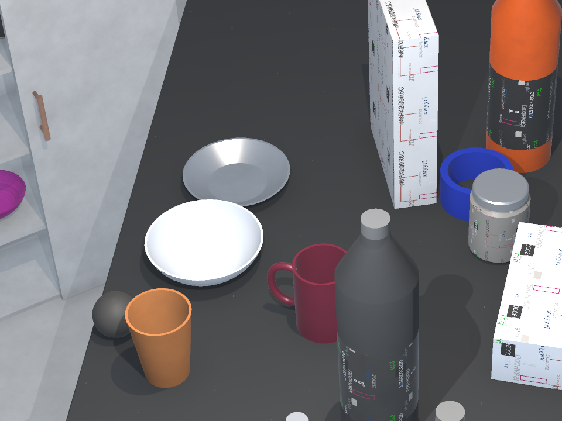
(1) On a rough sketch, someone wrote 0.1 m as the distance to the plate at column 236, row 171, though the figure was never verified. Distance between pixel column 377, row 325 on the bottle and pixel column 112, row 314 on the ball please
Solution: 0.4 m.
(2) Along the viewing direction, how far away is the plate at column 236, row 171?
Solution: 2.1 m.
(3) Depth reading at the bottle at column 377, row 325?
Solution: 1.6 m.
